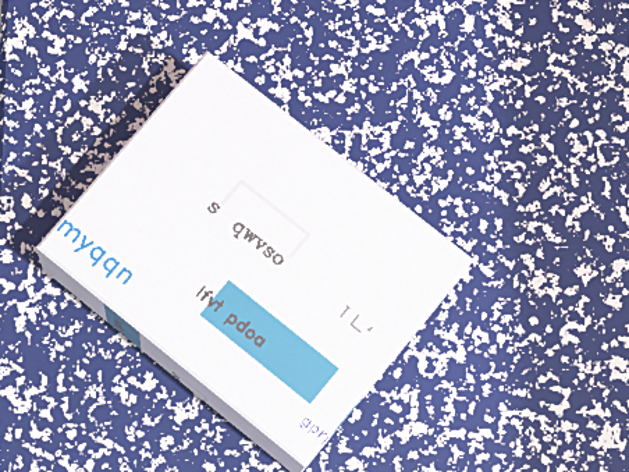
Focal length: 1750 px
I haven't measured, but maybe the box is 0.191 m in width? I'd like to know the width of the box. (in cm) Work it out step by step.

Distance from the camera ≈ 44.5 cm
Opposite edges: (119, 151), (385, 368)
Size in pixels = √((385 - 119)² + (368 - 151)²) = 343 px
Physical size = distance from the camera · size in pixels / focal length = 44.5 · 343 / 1750 = 8.7 cm
